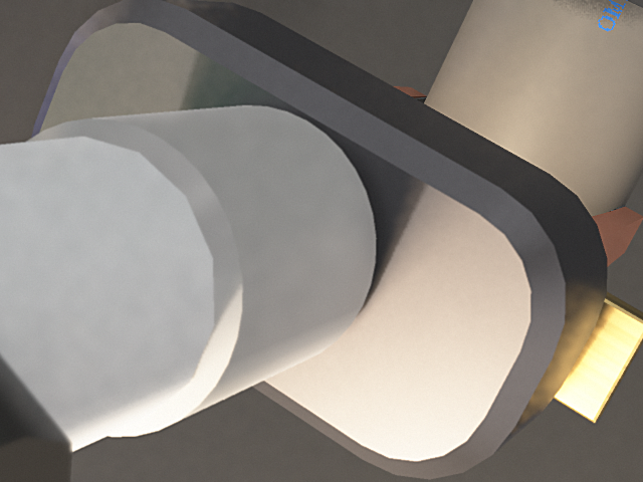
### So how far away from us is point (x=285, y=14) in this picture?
Its depth is about 681 mm.

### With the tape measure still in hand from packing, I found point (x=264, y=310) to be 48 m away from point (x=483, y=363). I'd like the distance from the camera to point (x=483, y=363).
It's about 226 mm away.

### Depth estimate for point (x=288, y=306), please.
Depth: 201 mm.

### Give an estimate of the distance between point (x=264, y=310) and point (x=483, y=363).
That 48 m doesn't fit this picture. I'd estimate 48 mm.

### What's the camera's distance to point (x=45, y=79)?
I'd say 667 mm.

